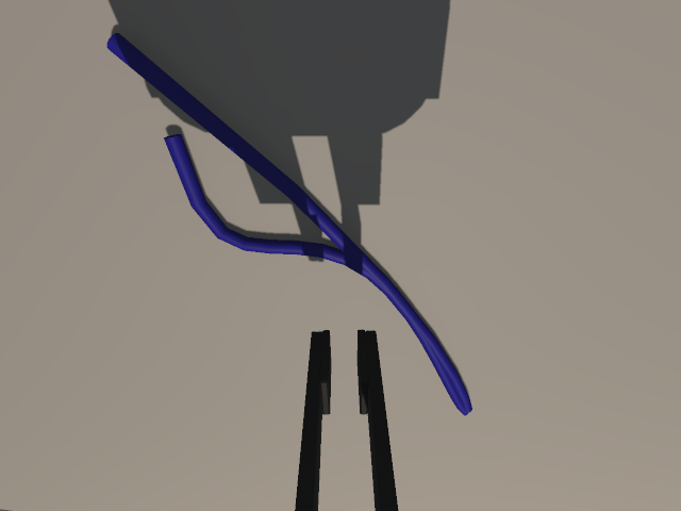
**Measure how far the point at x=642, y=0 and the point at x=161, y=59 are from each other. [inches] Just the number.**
5.7

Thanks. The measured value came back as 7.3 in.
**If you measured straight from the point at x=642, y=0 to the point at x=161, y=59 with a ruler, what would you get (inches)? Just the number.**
7.3

